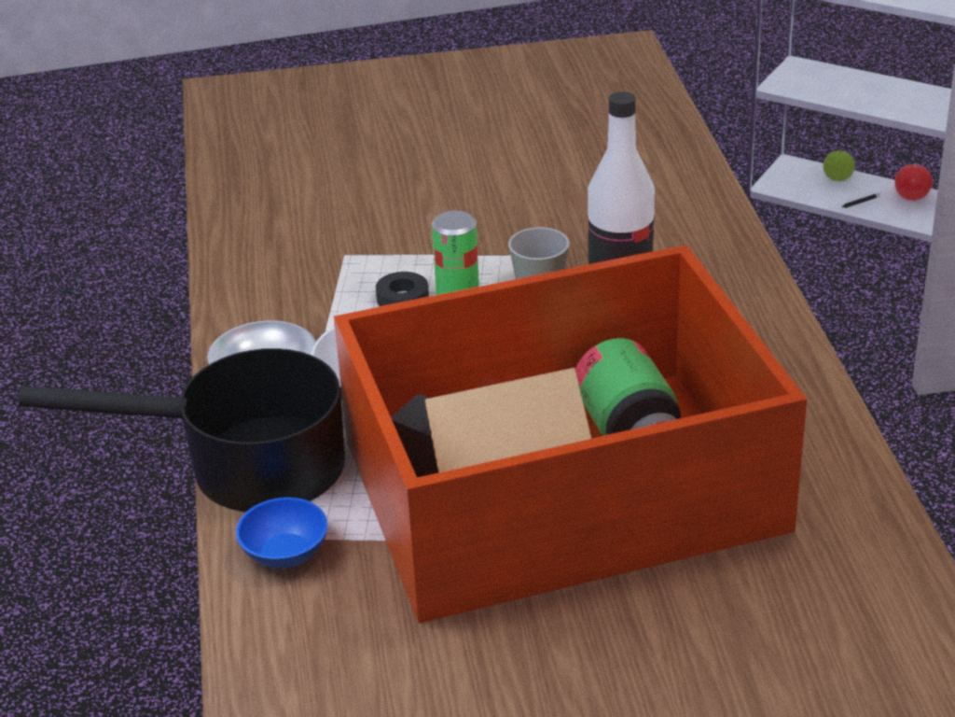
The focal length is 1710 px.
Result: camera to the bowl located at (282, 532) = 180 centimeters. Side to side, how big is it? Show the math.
Depth = 180.0 cm (given)
Edges: (236, 533), (325, 533)
Size in pixels = 325 − 236 = 89 px
Real size = depth × size in pixels / focal length = 180.0 × 89 / 1710 = 9.4 cm
